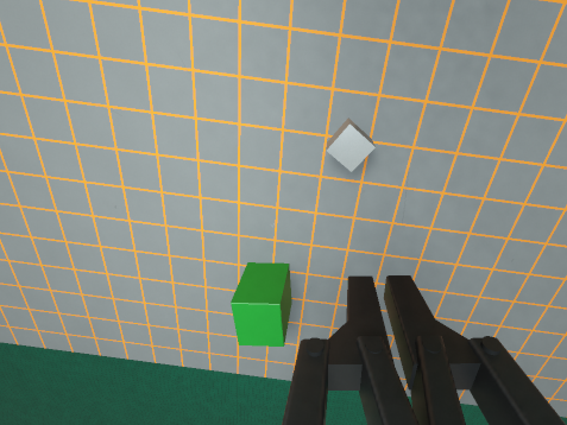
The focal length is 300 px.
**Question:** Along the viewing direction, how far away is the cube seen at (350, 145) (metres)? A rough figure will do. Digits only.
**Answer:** 0.2

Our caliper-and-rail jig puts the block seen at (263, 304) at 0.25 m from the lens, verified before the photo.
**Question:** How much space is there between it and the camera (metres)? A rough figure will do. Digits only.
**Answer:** 0.25

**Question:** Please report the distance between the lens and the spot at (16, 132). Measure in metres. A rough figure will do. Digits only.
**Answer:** 0.28

